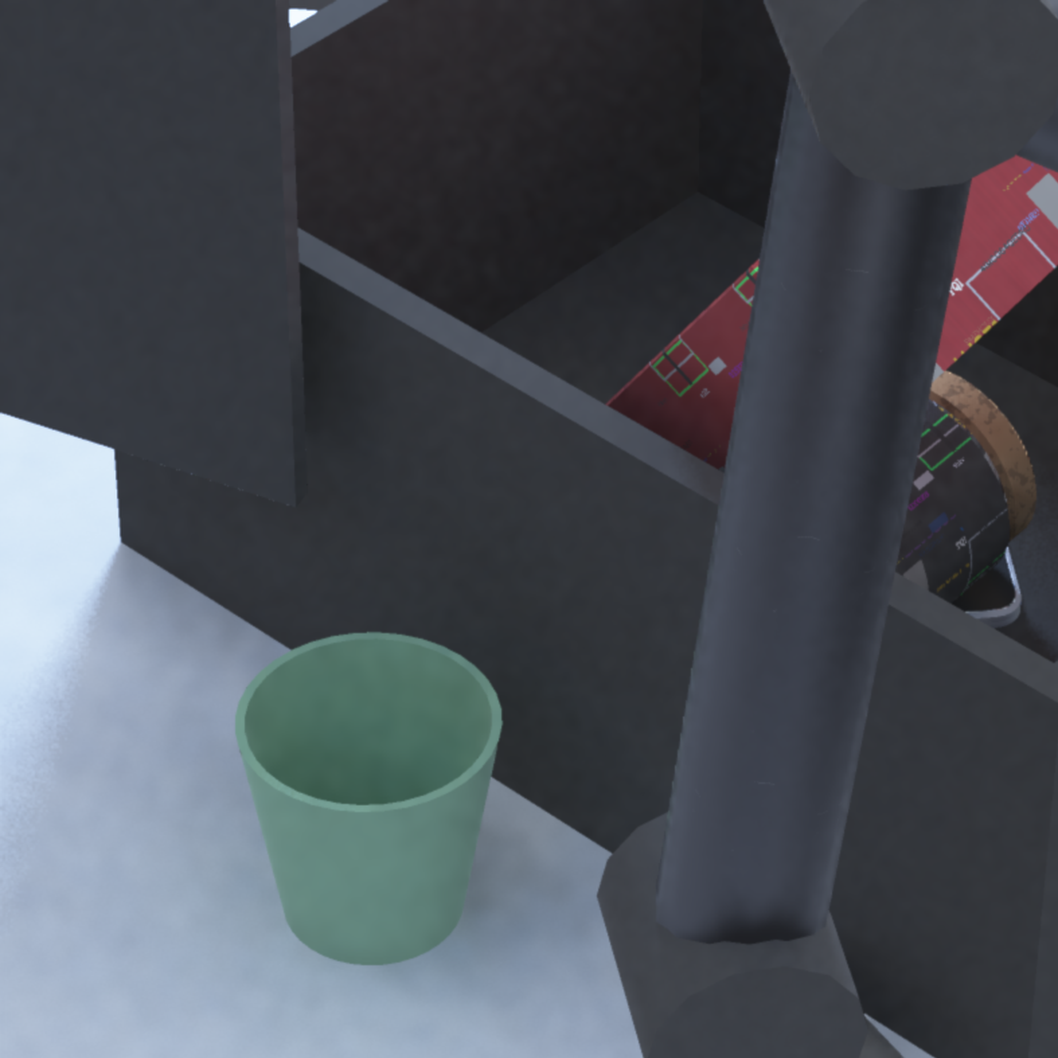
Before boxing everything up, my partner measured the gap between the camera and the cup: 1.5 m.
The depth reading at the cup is 1.5 m.
